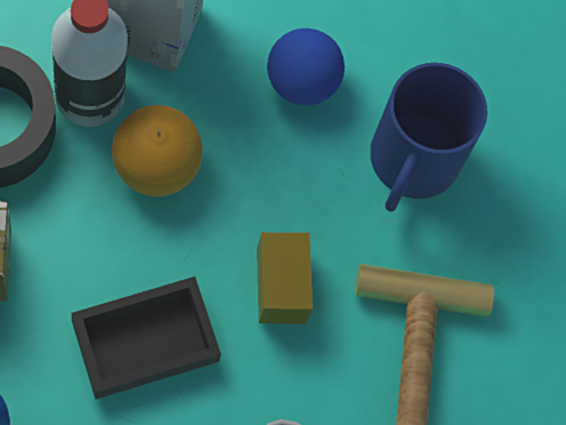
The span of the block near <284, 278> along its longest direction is 0.07 metres.
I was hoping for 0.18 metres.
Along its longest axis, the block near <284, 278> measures 0.07 metres.
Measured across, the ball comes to 0.06 metres.
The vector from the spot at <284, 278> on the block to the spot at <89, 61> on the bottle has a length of 0.24 metres.
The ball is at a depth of 1.46 metres.
